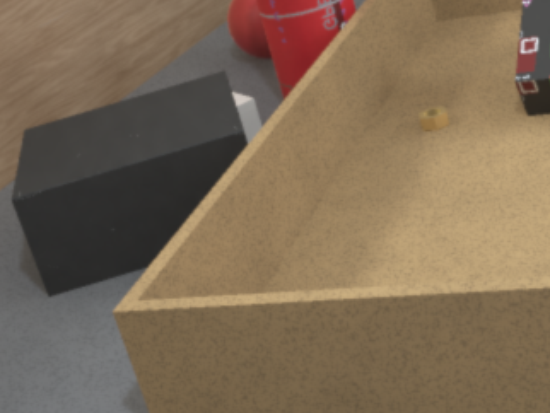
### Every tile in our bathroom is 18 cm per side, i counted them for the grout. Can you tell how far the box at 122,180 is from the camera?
About 80 cm.

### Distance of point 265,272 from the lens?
About 75 cm.

